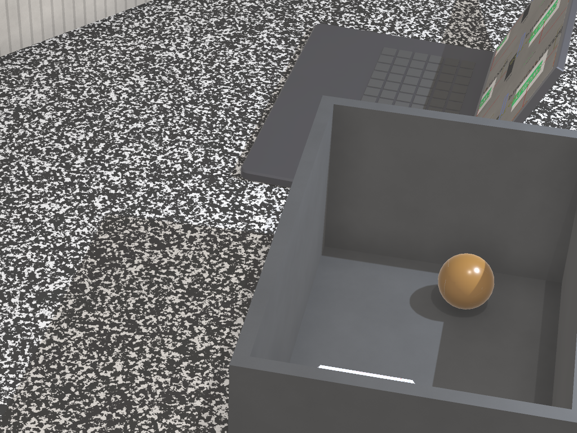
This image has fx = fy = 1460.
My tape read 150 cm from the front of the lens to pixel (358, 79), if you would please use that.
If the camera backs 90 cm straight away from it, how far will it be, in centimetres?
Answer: 240 cm
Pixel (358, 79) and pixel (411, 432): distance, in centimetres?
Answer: 62 cm
